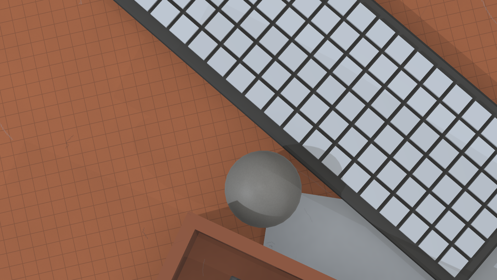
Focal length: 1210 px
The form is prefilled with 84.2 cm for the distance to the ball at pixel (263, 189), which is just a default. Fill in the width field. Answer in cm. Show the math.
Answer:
Depth ≈ 87.7 cm
Opposite edges: (224, 189), (301, 189)
Size in pixels = 301 − 224 = 77 px
Physical size = depth × size in pixels / focal length = 87.7 × 77 / 1210 = 5.6 cm
